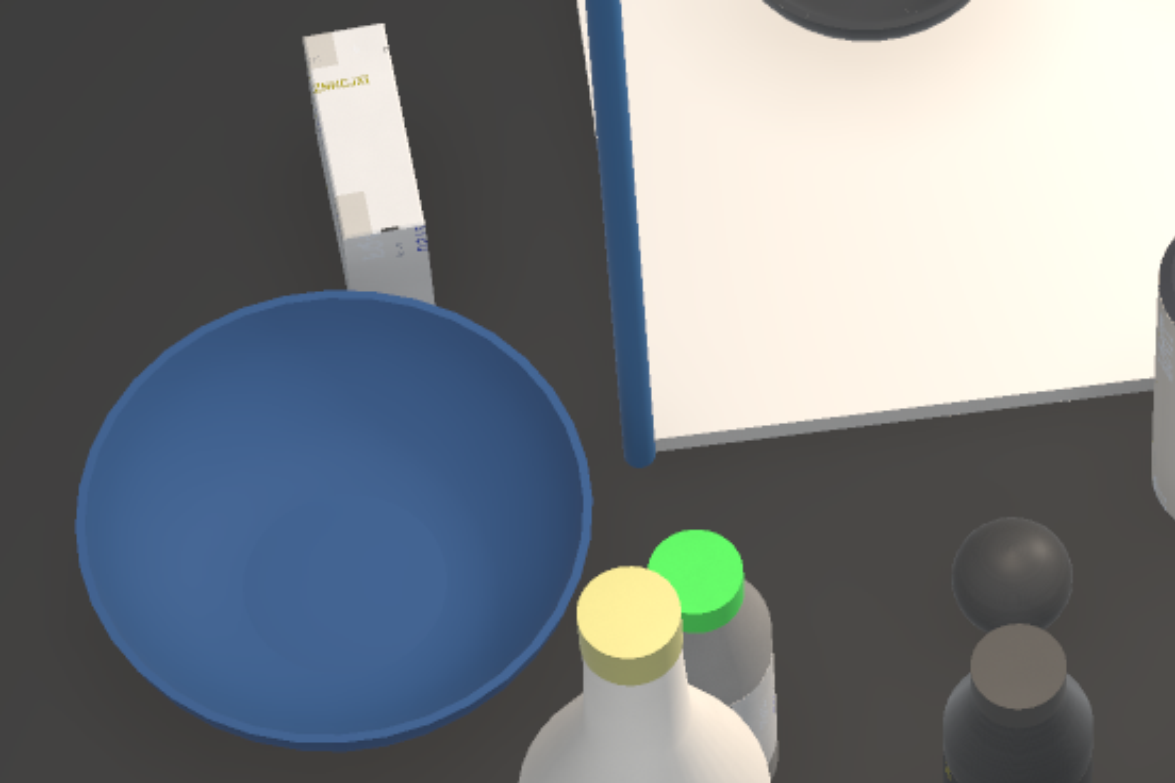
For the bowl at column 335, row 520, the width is 0.17m.
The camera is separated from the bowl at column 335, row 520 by 2.61m.
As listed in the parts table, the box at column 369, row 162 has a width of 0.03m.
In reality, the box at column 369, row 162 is 0.03m wide.
